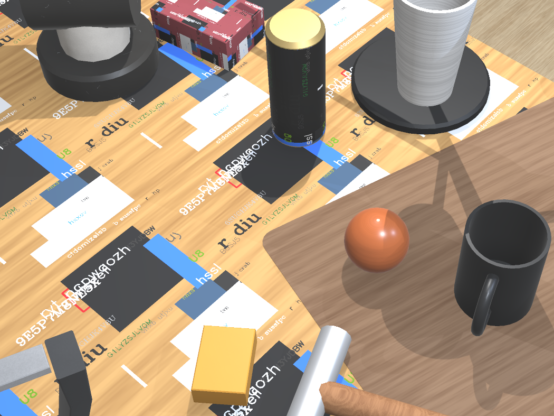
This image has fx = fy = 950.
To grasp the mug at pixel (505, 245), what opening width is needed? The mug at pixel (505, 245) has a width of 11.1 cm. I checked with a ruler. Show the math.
Actual span ≈ 11.1 cm (from the question)
No estimate is needed, so the answer is 11.1 cm.
